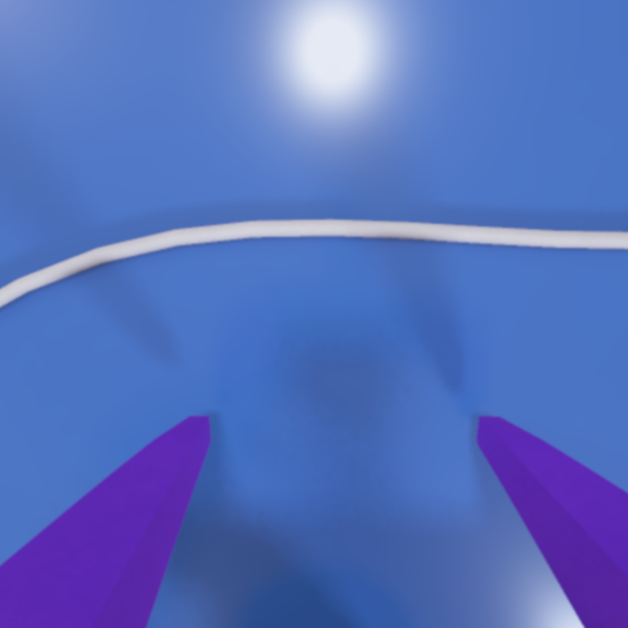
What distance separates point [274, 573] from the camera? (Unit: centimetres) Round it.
16 cm
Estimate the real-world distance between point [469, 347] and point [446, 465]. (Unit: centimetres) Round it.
4 cm
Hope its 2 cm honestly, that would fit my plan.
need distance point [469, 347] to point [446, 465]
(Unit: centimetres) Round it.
4 cm
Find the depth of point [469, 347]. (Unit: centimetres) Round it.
14 cm
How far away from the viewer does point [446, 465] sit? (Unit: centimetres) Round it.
15 cm
